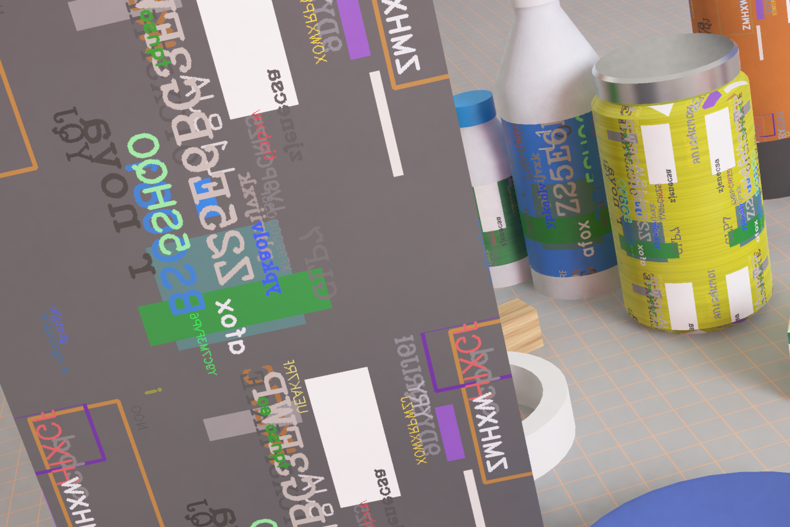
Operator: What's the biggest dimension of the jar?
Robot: ~161 mm
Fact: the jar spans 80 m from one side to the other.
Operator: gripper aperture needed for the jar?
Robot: About 80 mm, going by the photo. Is 80 m a typo?
